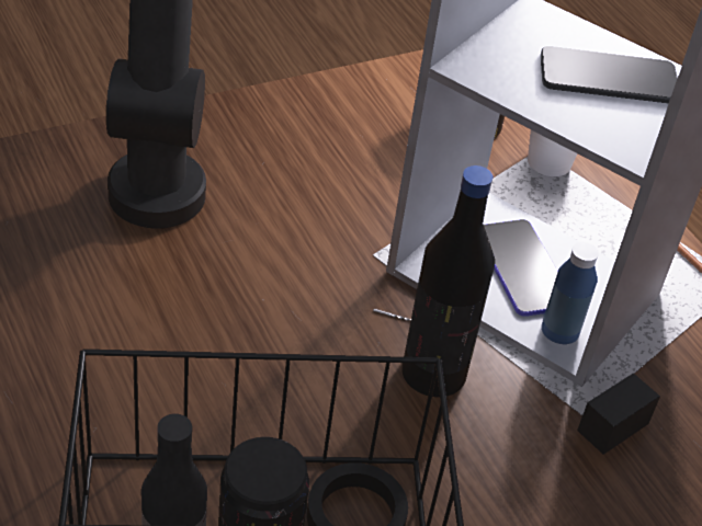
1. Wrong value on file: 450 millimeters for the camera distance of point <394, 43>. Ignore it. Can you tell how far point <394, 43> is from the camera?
Roughly 3418 millimeters.
